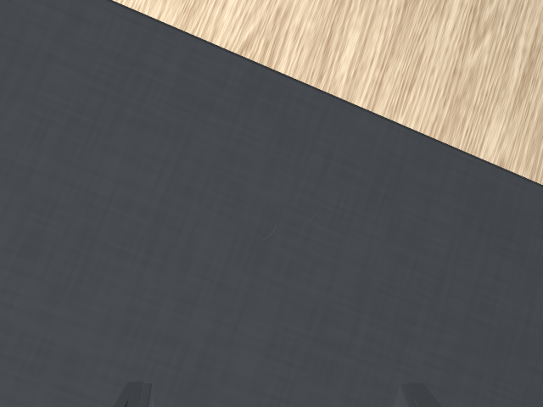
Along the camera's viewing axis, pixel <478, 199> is 9 inches out.
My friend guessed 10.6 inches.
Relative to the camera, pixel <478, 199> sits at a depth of 9 inches.
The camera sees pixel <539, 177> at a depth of 43.4 inches.
